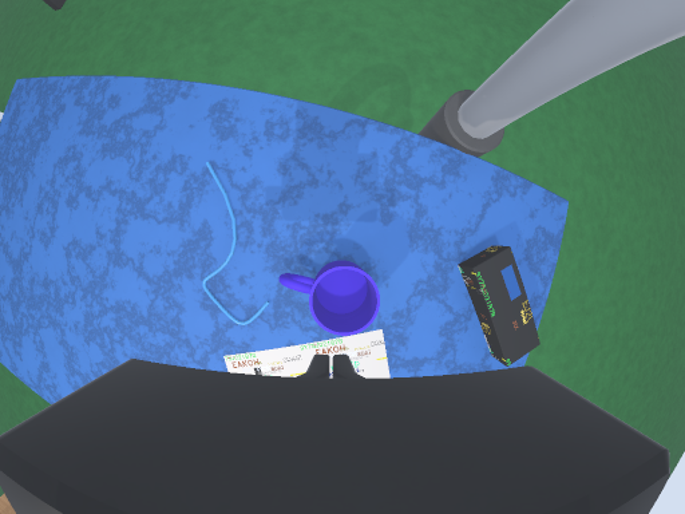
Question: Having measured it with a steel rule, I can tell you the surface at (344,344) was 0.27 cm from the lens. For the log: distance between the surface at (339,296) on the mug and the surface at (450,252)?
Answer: Roughly 15.1 cm

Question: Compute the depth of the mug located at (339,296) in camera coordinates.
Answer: Roughly 37.2 cm

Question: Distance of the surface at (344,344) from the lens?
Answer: About 38 cm, going by the photo. Is 0.27 cm a typo?

